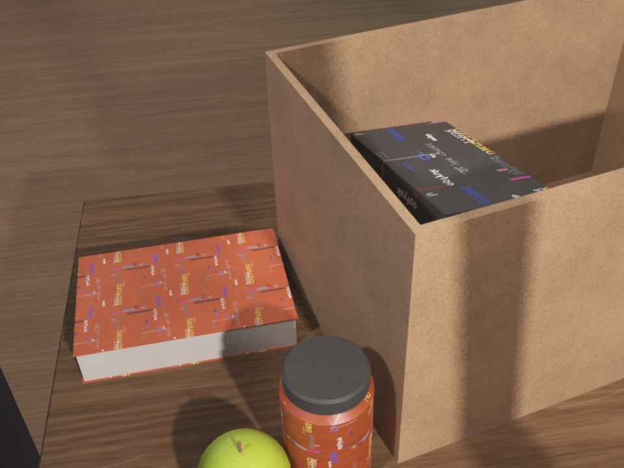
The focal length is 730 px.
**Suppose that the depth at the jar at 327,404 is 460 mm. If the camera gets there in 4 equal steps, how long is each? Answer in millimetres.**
Going by the figure you gave, it's 115 mm.

